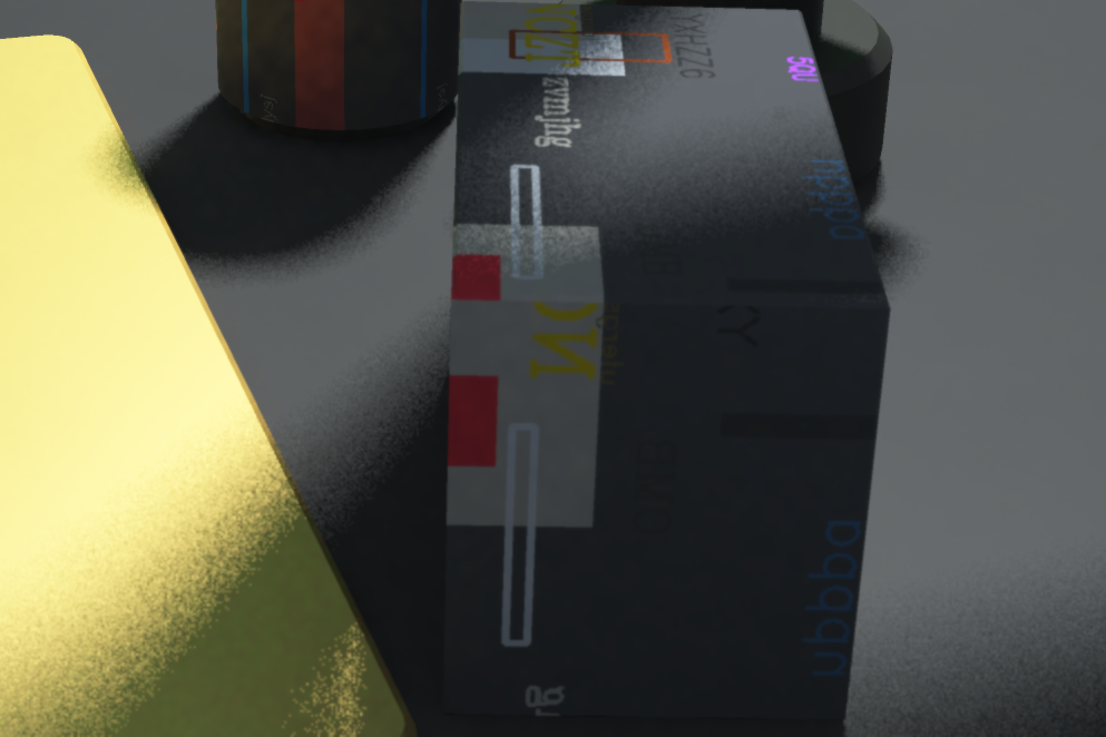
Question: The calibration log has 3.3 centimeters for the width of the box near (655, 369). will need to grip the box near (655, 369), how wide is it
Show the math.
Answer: Physical span ≈ 3.3 cm (as stated)
So the width is 3.3 cm.
